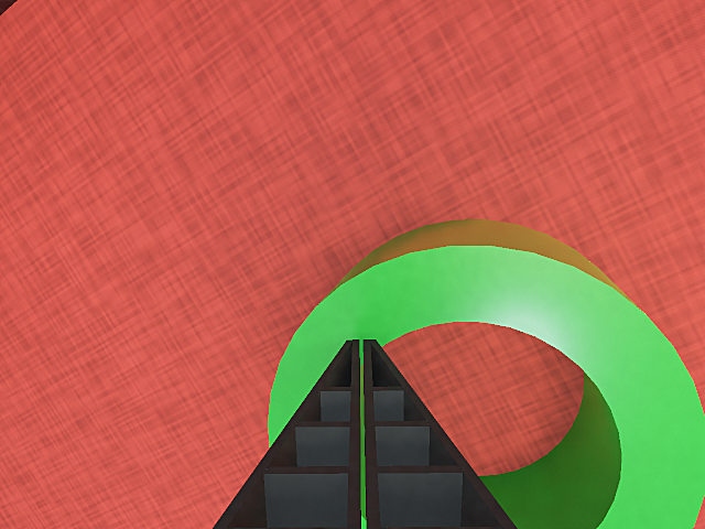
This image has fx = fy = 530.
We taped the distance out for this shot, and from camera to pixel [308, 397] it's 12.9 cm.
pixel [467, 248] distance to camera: 15.7 cm.
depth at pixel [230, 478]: 26.2 cm.
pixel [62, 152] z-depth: 24.3 cm.
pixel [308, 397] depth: 12.9 cm.
